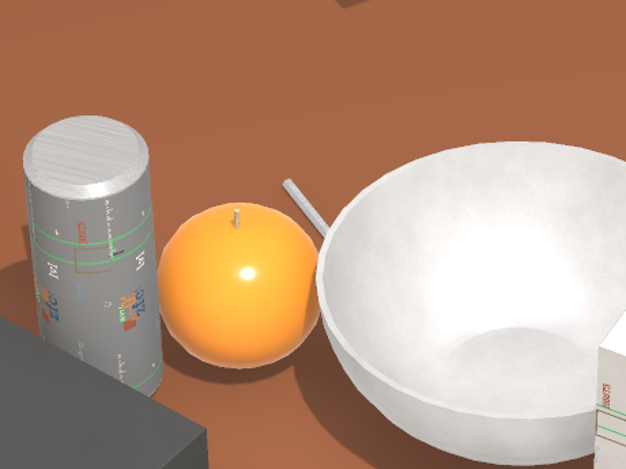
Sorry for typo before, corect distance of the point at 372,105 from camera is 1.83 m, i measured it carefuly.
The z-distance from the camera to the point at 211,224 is 1.67 m.
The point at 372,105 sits 1.83 m from the camera.
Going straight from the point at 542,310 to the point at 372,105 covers 0.17 m.
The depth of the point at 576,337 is 1.7 m.
